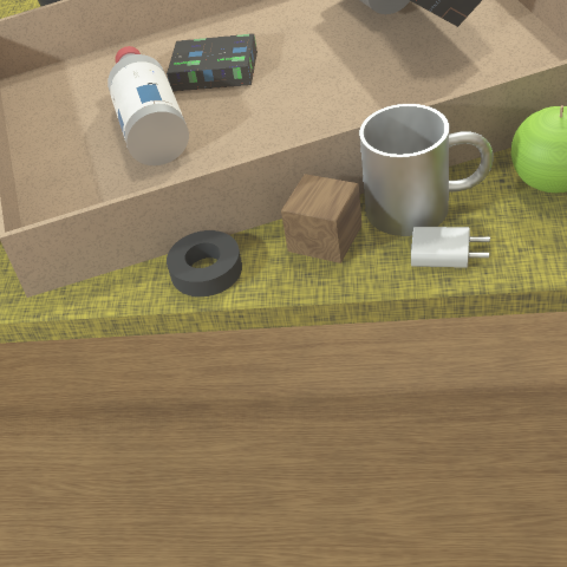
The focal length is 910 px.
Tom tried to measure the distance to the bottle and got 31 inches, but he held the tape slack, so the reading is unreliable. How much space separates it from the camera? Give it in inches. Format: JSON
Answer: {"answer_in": 35}
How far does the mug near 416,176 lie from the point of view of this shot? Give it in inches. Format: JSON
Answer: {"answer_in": 29}
